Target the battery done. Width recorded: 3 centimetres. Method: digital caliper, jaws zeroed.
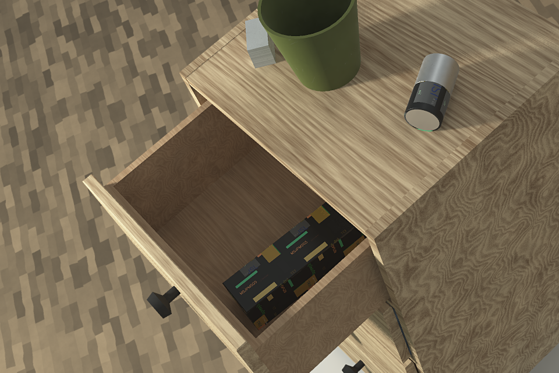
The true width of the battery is 3 centimetres.
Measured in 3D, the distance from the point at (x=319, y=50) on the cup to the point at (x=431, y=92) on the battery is 10 centimetres.
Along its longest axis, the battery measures 6 centimetres.
